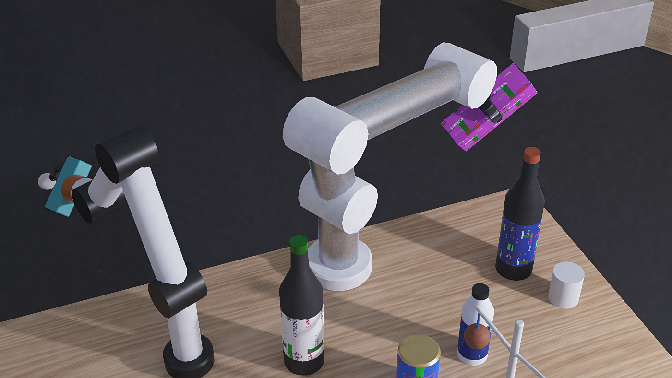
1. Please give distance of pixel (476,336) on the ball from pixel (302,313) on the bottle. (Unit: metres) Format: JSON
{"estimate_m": 0.3}
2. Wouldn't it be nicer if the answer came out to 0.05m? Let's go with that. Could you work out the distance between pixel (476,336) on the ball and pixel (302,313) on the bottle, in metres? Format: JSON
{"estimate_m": 0.3}
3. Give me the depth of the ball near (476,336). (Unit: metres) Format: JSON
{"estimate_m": 1.49}
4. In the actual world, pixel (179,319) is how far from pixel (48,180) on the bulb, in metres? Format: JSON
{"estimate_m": 0.48}
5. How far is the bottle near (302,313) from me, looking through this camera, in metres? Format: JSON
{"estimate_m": 1.58}
